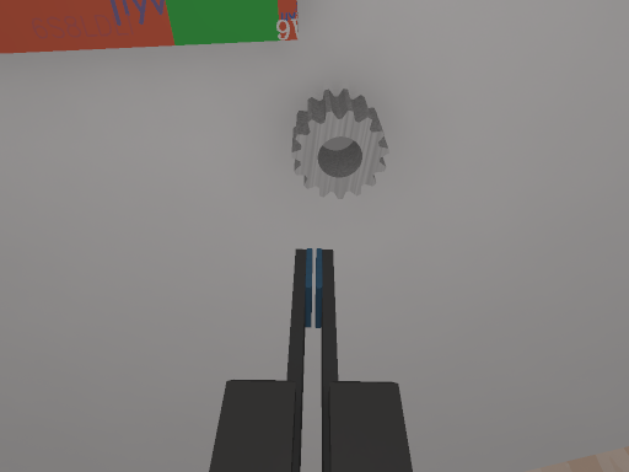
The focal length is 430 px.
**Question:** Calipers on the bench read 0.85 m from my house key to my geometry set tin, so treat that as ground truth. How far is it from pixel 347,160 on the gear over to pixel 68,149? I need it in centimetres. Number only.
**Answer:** 11

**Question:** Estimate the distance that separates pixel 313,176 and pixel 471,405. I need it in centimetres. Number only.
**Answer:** 20.9

